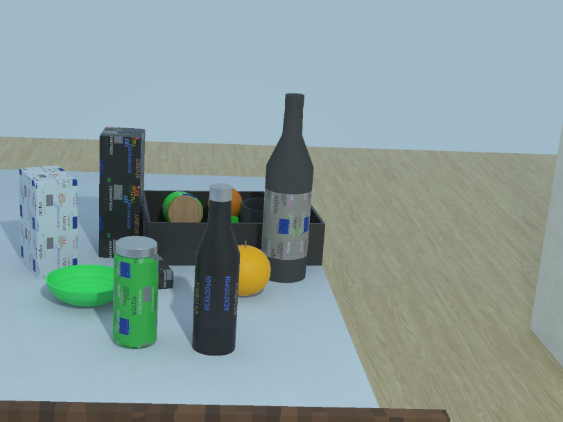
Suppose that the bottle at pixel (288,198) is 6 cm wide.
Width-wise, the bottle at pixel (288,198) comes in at 6 cm.
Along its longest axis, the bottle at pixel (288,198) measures 25 cm.
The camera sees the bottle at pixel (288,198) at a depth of 134 cm.
